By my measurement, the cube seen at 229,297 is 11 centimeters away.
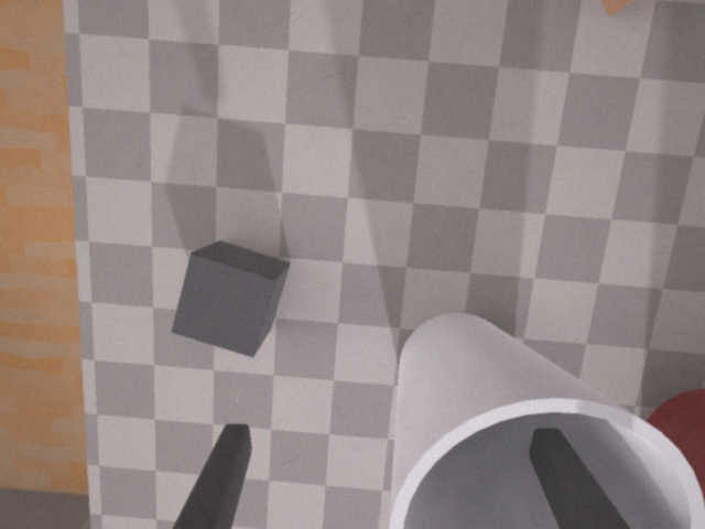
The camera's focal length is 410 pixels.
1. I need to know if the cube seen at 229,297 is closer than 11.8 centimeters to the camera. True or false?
True
